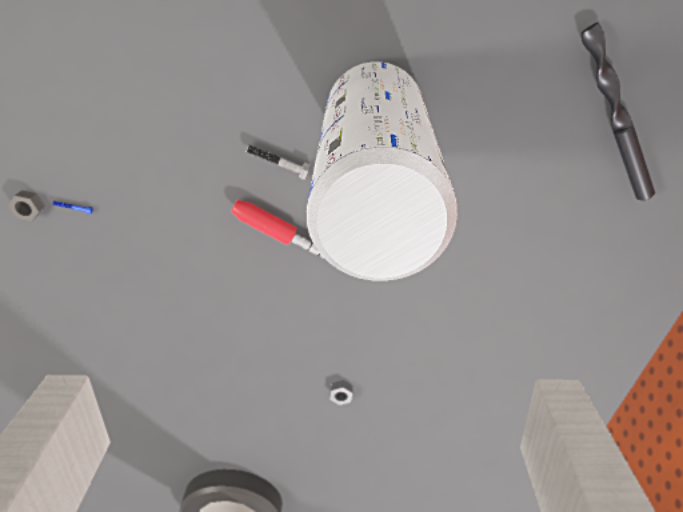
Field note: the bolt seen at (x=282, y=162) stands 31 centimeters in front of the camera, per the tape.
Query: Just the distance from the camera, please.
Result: 31 centimeters
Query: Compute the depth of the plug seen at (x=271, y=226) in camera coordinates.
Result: 32.7 centimeters
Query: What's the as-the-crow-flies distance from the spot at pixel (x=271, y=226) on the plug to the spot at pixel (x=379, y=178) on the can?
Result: 16 centimeters
